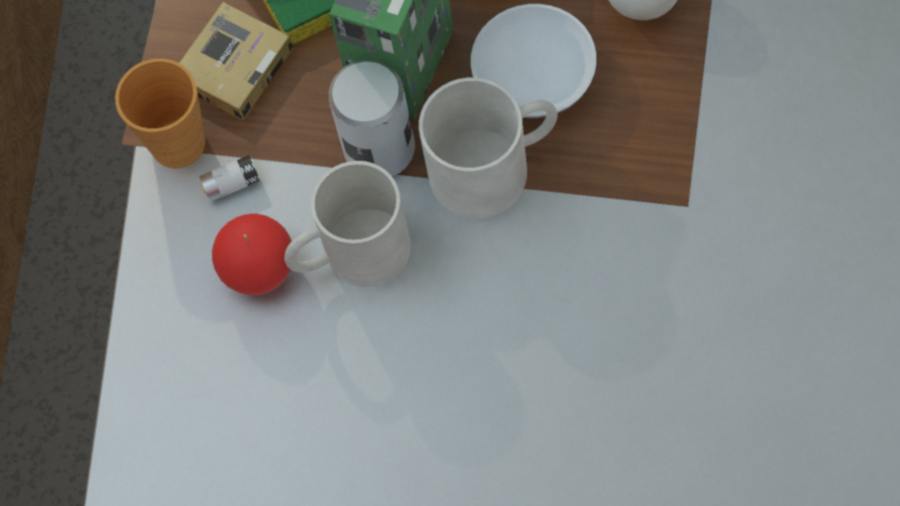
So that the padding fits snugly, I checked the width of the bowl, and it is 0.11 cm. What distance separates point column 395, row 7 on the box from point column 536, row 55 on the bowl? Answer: About 0.21 m
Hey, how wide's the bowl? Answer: 0.11 cm can't be right. It looks like about 0.11 m.
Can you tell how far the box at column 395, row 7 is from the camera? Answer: About 1.86 m
